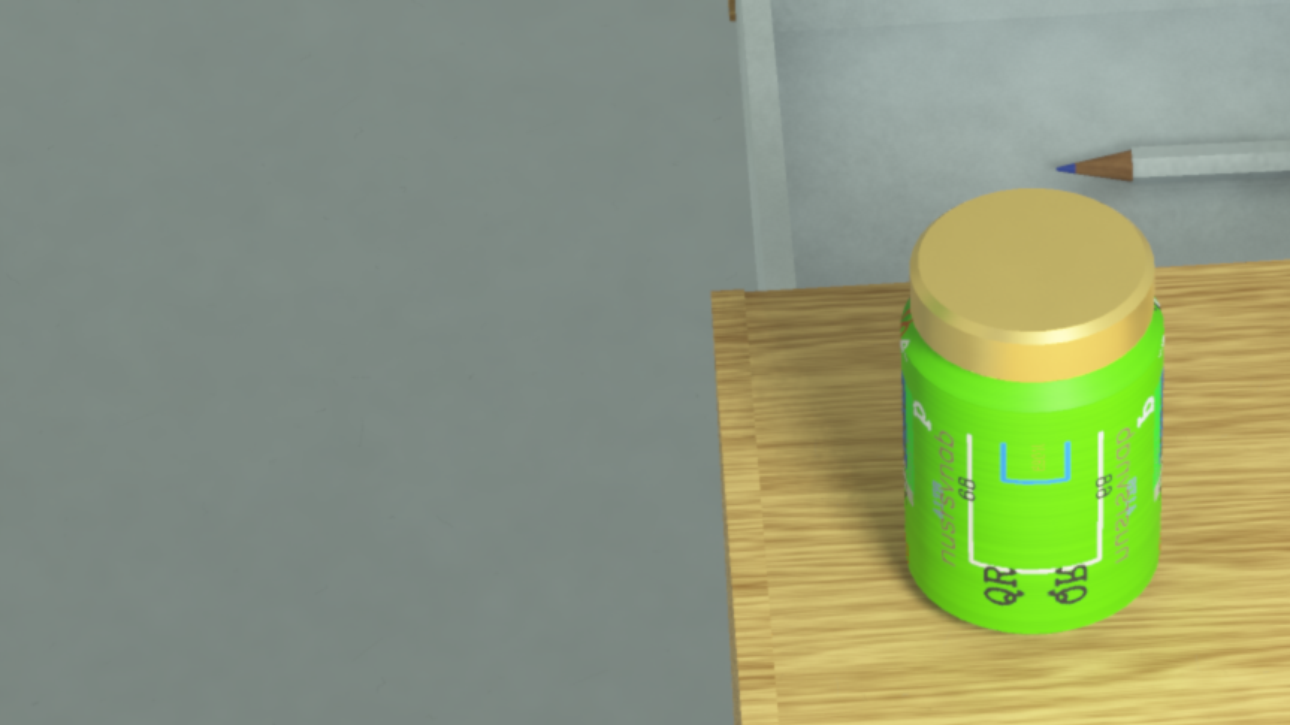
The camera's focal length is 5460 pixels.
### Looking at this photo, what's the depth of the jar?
~1.24 m

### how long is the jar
~0.1 m

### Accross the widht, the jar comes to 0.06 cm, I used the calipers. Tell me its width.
That 0.06 cm doesn't fit this picture. I'd estimate 0.06 m.

